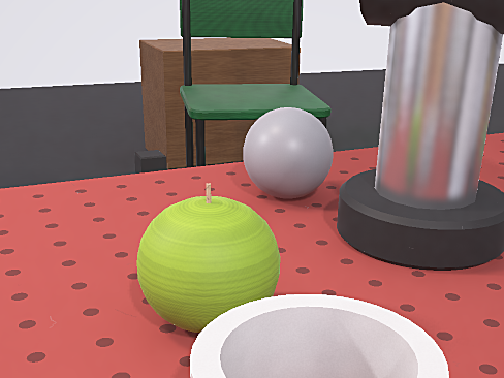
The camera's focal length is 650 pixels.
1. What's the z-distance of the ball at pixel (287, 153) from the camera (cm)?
The camera sees the ball at pixel (287, 153) at a depth of 50 centimeters.
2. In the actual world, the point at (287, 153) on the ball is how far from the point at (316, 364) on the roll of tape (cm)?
Taking depth into account, the point at (287, 153) on the ball and the point at (316, 364) on the roll of tape are 23.9 centimeters apart.
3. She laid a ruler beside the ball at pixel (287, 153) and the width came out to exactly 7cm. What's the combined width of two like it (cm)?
Going by the figure you gave, it's 14 centimeters.
